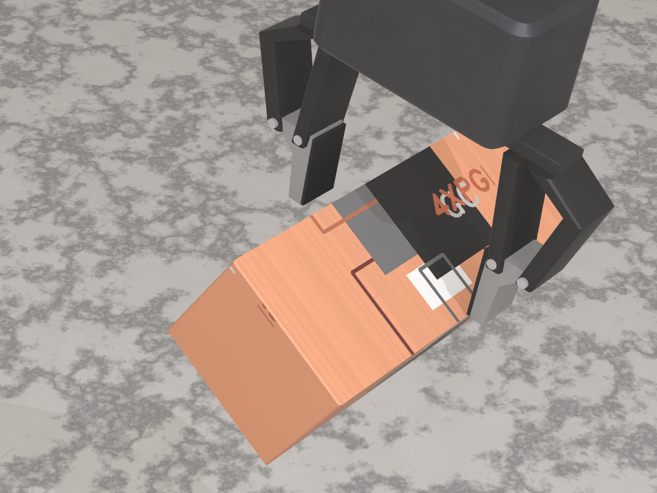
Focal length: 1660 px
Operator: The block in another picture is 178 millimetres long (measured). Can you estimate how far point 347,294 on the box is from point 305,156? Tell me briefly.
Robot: Straight-line distance, point 347,294 on the box to point 305,156: 78 millimetres.
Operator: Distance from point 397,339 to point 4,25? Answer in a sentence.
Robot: The vector from point 4,25 to point 397,339 has a length of 1868 millimetres.
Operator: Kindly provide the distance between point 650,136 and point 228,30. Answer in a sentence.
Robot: In the real scene, point 650,136 and point 228,30 are separated by 638 millimetres, point to point.
